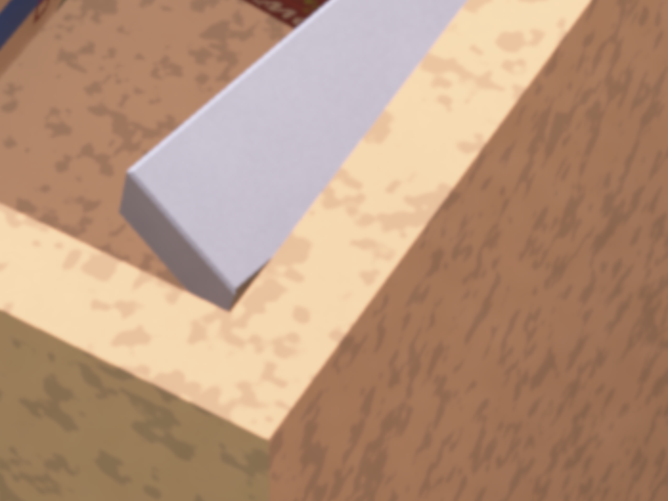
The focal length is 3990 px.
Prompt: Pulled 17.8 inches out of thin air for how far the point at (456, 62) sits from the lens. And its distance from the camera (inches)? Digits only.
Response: 16.9

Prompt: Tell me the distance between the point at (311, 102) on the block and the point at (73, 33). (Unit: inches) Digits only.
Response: 7.1

